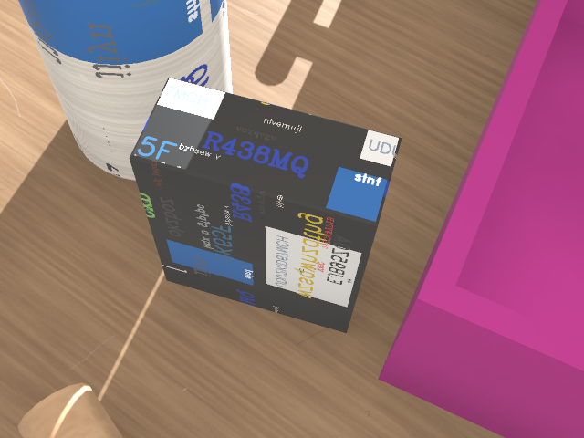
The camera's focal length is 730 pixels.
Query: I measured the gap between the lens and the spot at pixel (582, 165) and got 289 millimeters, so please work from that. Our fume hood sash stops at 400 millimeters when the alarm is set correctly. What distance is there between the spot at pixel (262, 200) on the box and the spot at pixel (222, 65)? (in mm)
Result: around 80 millimeters
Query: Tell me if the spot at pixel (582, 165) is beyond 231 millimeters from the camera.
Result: yes
